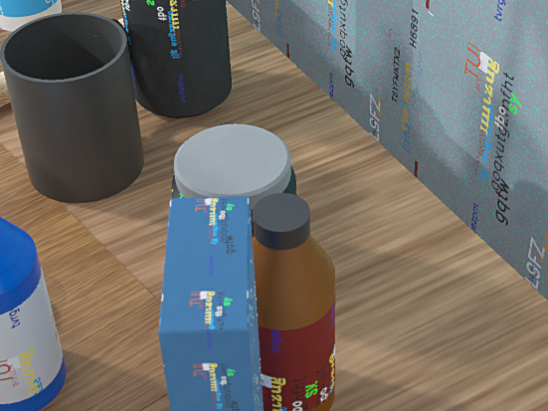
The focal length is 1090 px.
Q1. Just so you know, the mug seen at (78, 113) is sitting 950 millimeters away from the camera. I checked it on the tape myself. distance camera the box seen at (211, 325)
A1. 583 millimeters

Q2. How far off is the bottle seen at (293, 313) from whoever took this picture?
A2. 732 millimeters

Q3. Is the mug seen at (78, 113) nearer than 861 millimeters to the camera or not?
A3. no

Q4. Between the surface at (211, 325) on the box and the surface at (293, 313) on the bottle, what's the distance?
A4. 157 millimeters

